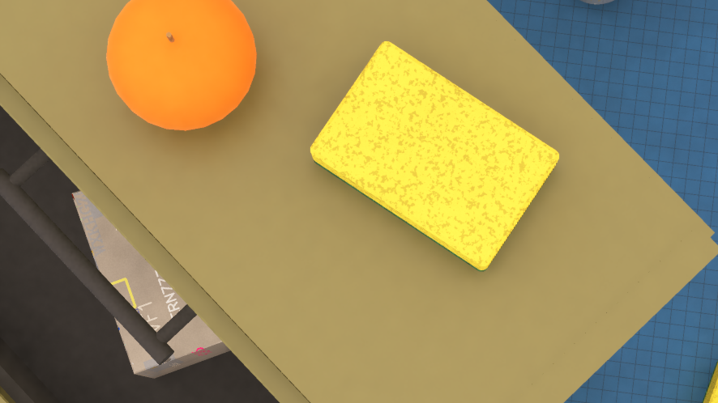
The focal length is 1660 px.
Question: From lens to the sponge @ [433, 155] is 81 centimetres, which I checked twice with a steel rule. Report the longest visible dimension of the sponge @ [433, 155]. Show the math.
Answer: Depth = 81.0 cm (given)
Opposite edges: (345, 97), (522, 214)
Apparent span = sqrt((522 - 345)**2 + (214 - 97)**2) = 212 px
Physical span = depth * apparent span / focal length = 81.0 * 212 / 1660 = 10.3 cm
